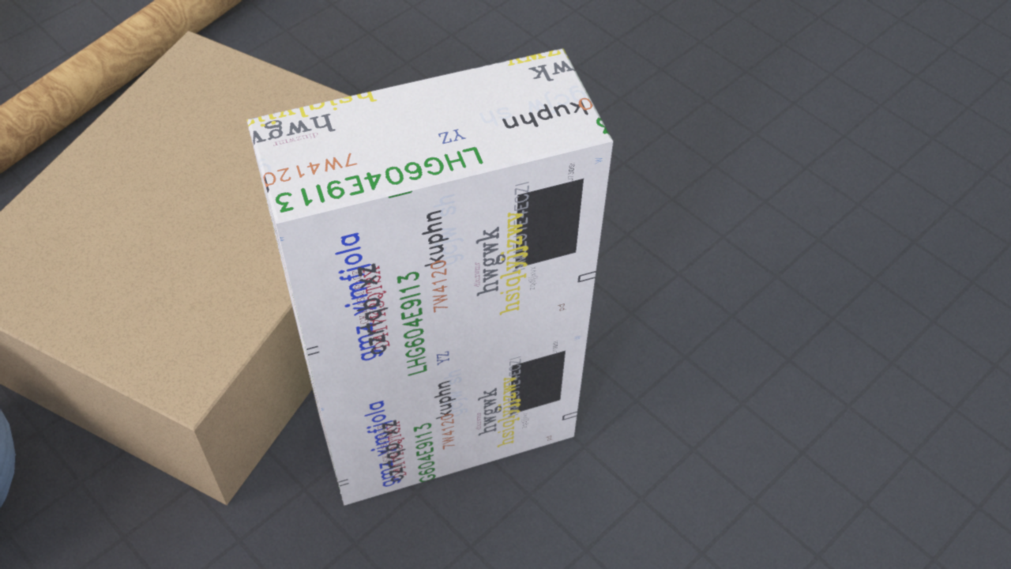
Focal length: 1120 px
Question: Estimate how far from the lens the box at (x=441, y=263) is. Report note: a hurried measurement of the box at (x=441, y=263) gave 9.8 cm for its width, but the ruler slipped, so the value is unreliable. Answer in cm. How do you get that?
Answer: Actual size ≈ 9.7 cm
Edges: (294, 312), (599, 237)
Apparent size = √((599 − 294)² + (312 − 237)²) = 314 px
Depth = focal length × actual size / apparent size = 1120 × 9.7 / 314 = 34.6 cm
